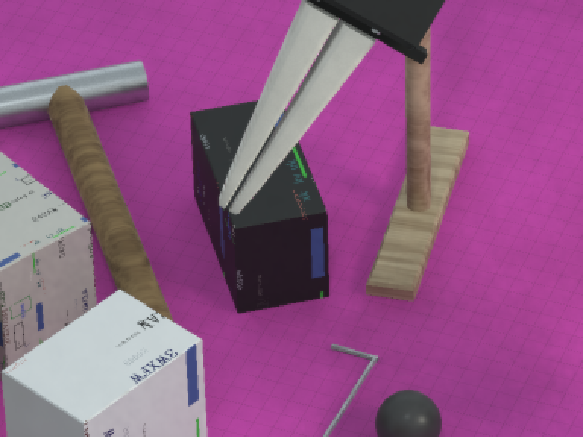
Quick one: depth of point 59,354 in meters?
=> 2.29 meters
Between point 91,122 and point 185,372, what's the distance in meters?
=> 0.4 meters
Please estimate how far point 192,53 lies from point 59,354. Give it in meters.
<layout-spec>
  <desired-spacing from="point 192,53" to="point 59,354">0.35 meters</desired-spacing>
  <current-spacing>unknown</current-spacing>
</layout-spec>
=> 0.5 meters
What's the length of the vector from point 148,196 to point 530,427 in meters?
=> 0.32 meters
